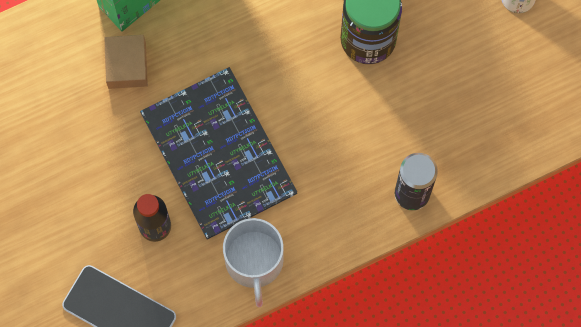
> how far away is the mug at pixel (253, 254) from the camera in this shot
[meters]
2.36
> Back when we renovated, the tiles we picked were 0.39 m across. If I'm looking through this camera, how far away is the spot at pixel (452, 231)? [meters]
3
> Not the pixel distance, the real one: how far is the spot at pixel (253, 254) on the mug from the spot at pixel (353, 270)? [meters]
0.15
